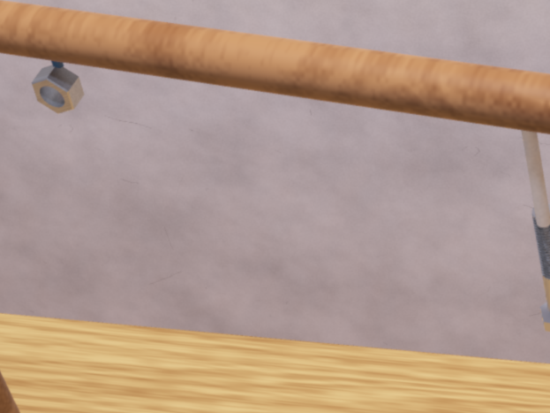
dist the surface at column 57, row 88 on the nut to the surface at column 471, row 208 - 645 millimeters.
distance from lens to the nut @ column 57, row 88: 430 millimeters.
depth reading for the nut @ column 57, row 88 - 430 millimeters.
